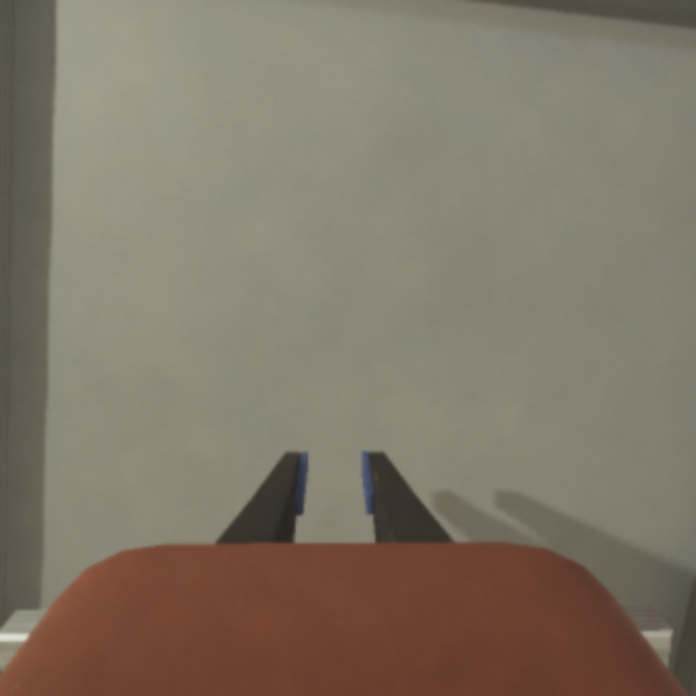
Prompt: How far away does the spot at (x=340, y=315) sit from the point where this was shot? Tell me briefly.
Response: The spot at (x=340, y=315) has a depth from the camera of 201 millimetres.

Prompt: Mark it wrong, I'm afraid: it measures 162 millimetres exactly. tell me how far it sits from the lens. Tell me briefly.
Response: The range from the camera to the spot at (x=340, y=315) is 162 millimetres.

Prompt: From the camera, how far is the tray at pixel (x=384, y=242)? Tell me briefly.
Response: The tray at pixel (x=384, y=242) has a depth from the camera of 158 millimetres.

